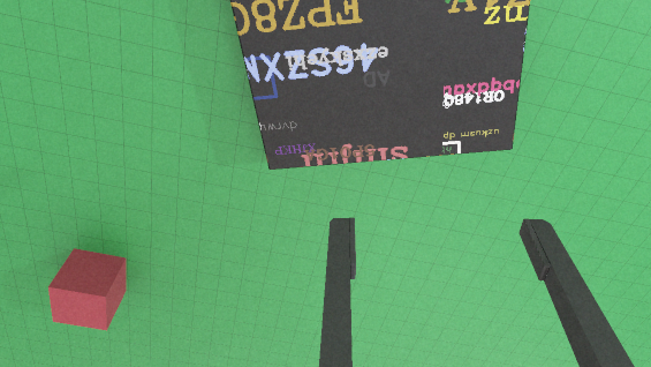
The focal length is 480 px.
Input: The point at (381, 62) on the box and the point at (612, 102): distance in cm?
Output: Approx. 11.6 centimetres
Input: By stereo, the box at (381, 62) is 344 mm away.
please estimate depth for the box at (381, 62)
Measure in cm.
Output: 34.4 centimetres
